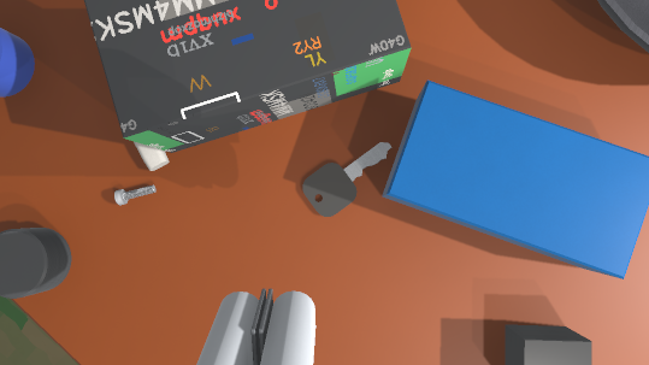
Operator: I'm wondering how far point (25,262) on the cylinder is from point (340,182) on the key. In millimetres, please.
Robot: approx. 151 millimeters
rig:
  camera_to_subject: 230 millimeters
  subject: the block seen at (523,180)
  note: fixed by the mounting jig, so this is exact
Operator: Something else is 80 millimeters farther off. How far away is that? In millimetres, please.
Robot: 310 millimeters
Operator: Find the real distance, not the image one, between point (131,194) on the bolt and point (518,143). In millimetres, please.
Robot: approx. 195 millimeters
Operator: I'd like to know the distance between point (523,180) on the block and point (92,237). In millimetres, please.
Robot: approx. 222 millimeters
